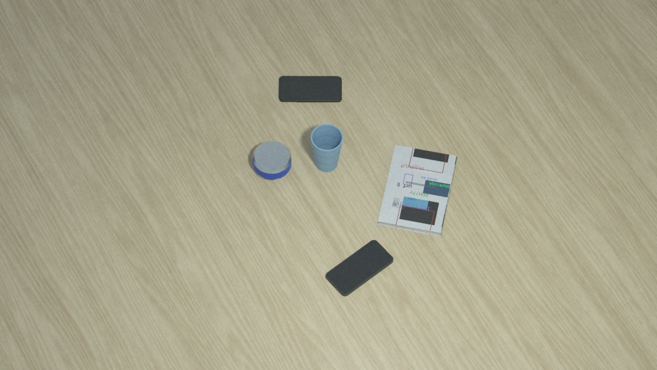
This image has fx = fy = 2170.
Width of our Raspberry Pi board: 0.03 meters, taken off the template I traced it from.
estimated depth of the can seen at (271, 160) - 4.75 meters
